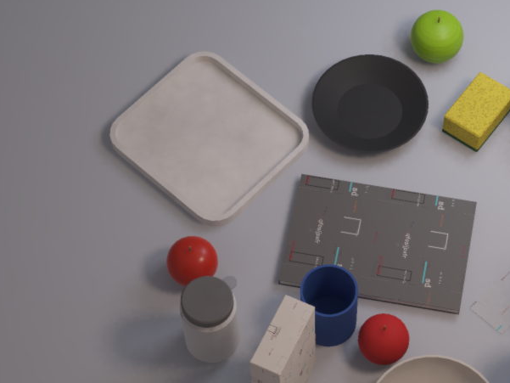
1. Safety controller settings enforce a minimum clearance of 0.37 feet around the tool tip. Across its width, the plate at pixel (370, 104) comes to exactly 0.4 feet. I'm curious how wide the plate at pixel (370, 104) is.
0.4 feet.
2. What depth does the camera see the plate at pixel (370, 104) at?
5.3 feet.
